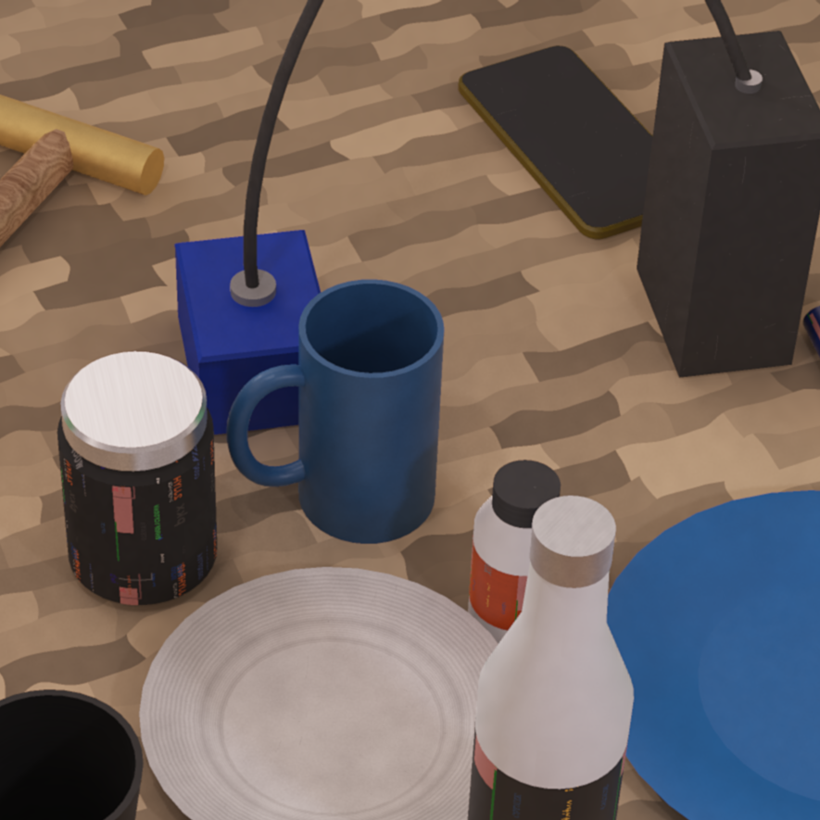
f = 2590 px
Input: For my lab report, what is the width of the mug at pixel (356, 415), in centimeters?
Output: 9.7 centimetres
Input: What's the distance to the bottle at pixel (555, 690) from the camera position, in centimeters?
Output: 96.7 centimetres
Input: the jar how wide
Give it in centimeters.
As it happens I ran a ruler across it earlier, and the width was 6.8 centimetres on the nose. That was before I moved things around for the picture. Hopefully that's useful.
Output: 6.8 centimetres
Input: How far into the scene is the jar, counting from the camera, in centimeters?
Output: 112.9 centimetres
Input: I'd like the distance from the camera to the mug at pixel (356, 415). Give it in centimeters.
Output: 116 centimetres
